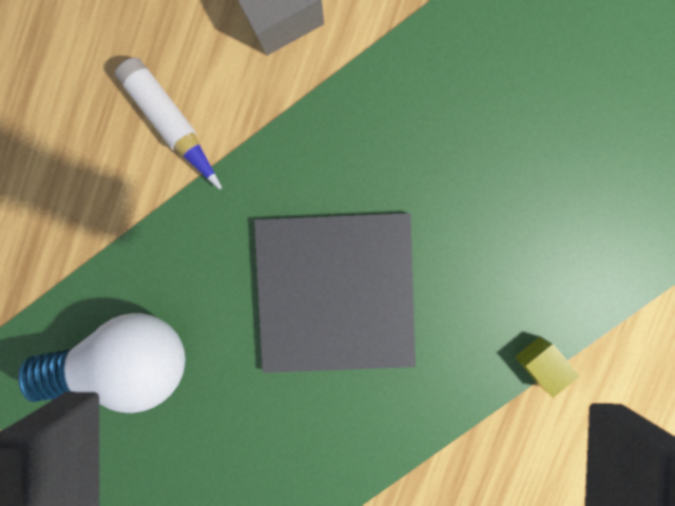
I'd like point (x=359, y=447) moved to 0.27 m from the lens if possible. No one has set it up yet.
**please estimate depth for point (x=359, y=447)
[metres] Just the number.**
0.326

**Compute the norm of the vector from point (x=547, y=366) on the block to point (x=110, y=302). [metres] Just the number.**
0.255

